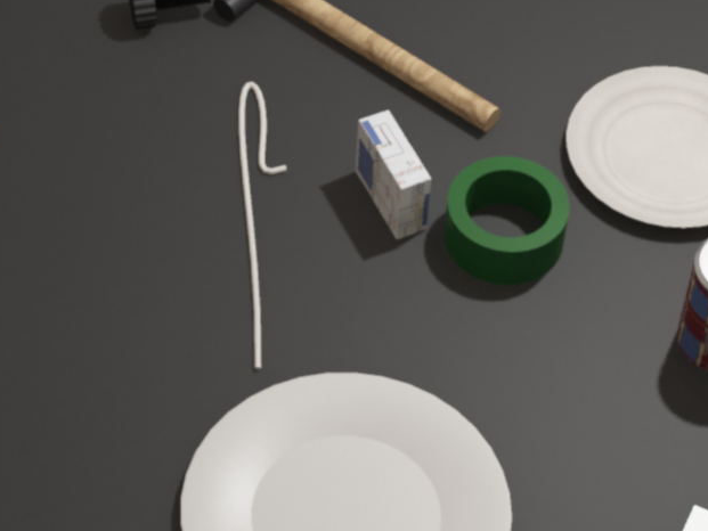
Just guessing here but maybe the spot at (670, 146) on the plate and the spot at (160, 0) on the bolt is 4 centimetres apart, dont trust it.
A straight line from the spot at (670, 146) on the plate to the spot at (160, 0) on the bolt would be 49 centimetres long.
